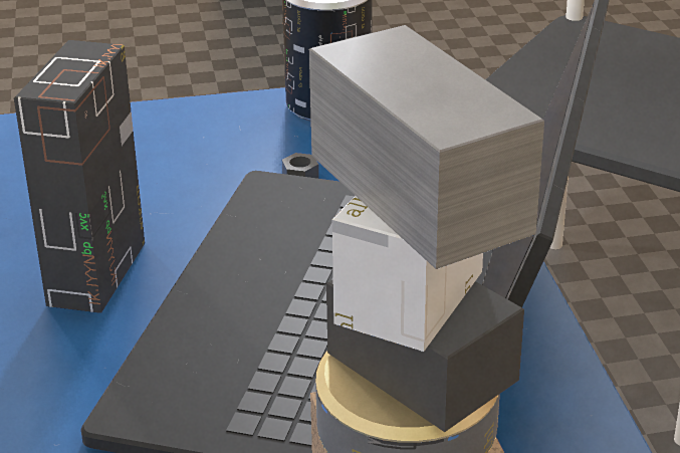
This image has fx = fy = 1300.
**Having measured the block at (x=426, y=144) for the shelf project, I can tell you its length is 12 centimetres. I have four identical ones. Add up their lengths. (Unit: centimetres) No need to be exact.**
48 centimetres.

